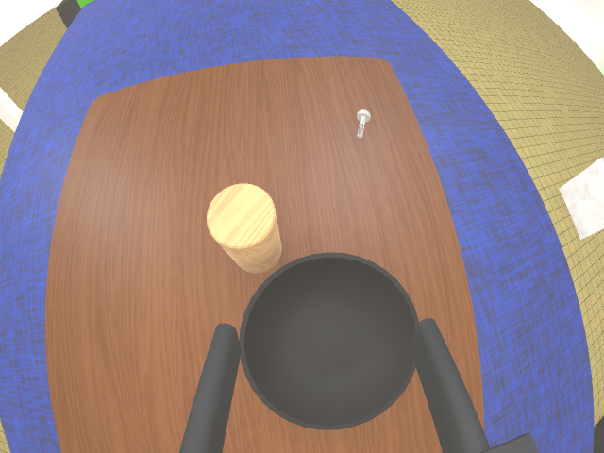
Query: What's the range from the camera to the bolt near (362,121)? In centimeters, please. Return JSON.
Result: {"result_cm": 22.3}
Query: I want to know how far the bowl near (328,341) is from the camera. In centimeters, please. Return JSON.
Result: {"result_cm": 16.7}
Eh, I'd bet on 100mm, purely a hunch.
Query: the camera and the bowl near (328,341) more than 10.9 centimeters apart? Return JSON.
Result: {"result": true}
